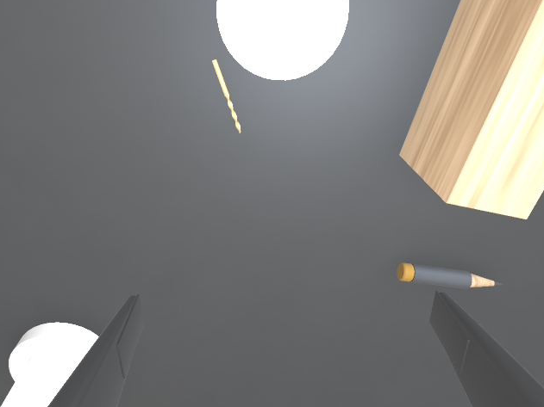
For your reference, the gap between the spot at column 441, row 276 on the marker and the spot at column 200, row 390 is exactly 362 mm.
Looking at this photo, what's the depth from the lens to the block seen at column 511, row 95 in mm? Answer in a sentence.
Relative to the camera, the block seen at column 511, row 95 sits at a depth of 306 mm.
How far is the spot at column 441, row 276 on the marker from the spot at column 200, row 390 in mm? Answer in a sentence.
Taking depth into account, the spot at column 441, row 276 on the marker and the spot at column 200, row 390 are 362 mm apart.
